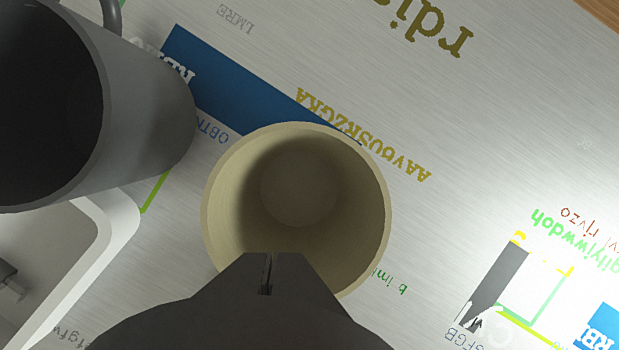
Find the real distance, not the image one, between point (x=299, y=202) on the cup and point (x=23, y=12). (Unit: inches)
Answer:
Approx. 6.8 inches.
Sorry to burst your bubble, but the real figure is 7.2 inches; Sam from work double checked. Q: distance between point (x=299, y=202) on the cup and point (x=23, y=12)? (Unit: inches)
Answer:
7.2 inches.
